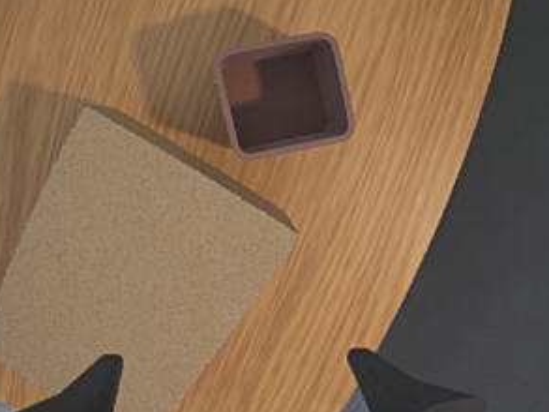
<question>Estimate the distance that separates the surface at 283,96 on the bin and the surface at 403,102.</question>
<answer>~12 centimeters</answer>
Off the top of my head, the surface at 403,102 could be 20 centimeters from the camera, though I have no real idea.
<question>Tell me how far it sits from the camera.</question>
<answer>~40 centimeters</answer>
